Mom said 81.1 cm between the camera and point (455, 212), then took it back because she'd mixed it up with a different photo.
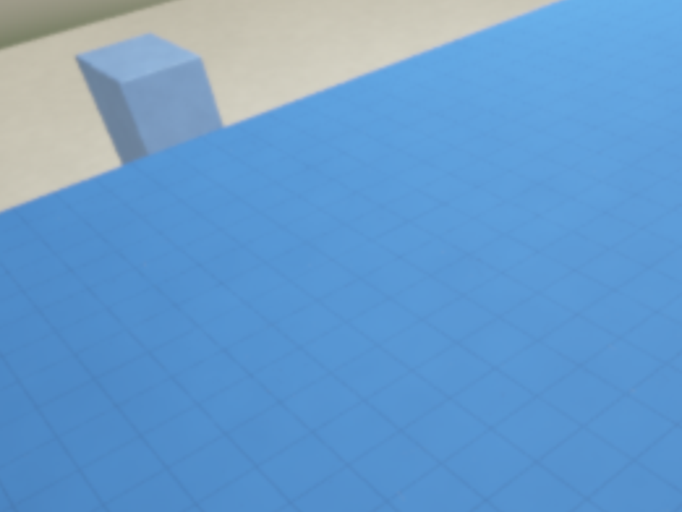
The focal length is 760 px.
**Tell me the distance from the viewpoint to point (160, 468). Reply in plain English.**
Looks like 48.6 cm.

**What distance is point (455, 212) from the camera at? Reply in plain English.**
Around 68.4 cm.

